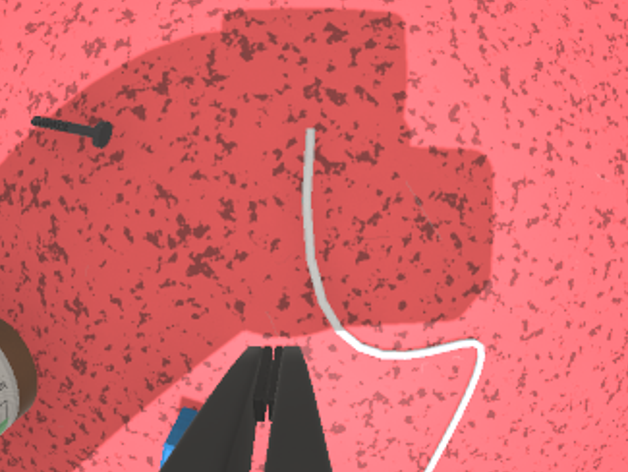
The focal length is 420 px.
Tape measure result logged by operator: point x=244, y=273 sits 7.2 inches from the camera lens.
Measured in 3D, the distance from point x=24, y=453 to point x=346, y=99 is 10.6 inches.
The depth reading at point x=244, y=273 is 7.2 inches.
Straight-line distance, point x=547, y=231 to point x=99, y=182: 8.6 inches.
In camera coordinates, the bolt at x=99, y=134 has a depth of 6.4 inches.
